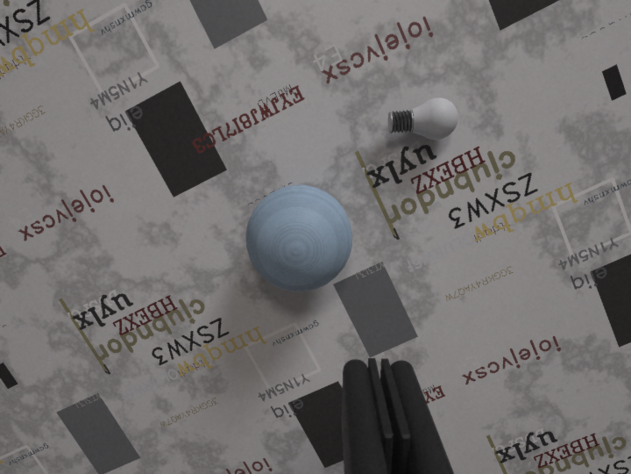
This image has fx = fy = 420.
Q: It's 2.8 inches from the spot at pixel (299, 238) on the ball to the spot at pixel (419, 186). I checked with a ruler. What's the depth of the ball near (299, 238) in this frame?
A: 6.1 inches.
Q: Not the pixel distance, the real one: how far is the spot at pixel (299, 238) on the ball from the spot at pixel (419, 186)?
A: 2.8 inches.
